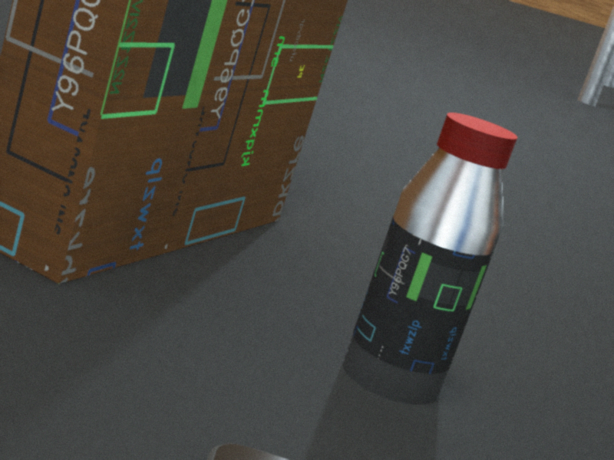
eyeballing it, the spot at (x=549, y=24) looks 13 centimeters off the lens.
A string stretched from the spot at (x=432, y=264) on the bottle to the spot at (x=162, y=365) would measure 11 centimeters.
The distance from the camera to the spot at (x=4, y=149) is 47 centimeters.
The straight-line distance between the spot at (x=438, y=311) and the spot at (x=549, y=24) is 290 centimeters.
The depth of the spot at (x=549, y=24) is 321 centimeters.
